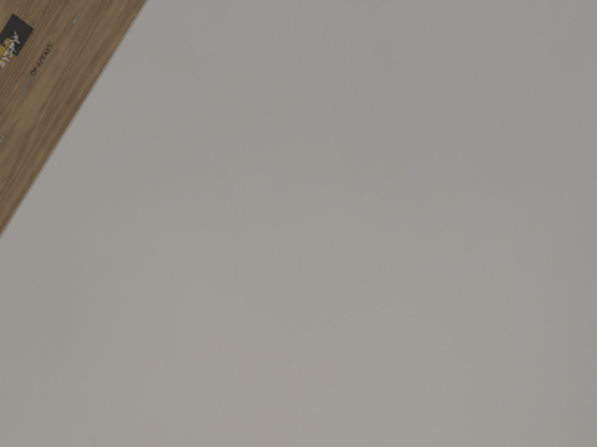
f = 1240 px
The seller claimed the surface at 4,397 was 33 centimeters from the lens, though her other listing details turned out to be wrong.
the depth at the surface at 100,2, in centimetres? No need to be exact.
144 centimeters
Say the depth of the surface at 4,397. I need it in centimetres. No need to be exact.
39 centimeters
